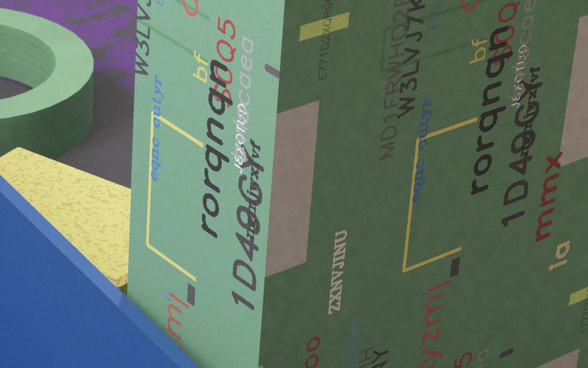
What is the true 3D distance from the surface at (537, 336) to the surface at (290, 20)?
176mm
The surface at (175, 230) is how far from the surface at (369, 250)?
54mm
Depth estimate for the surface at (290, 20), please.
535mm
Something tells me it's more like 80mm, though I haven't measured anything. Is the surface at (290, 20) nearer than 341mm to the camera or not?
No
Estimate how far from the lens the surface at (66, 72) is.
855mm
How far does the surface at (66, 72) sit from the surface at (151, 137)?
268mm
